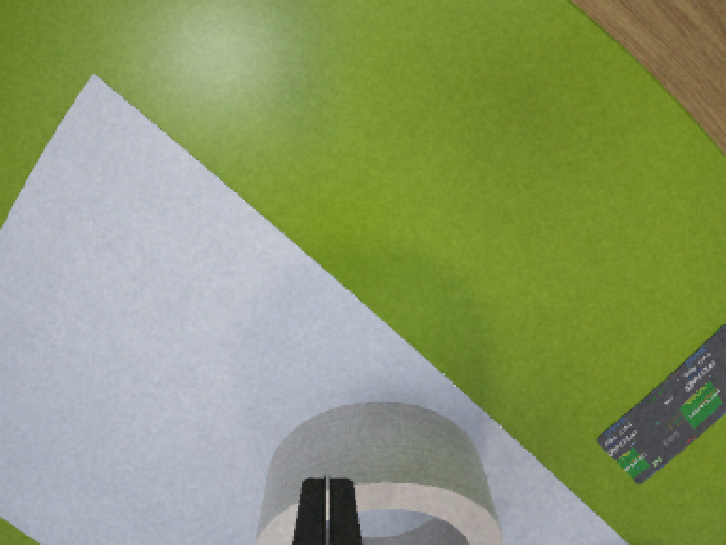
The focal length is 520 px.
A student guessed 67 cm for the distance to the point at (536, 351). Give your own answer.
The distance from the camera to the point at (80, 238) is 18 cm.
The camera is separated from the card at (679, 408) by 22 cm.
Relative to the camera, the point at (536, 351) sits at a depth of 21 cm.
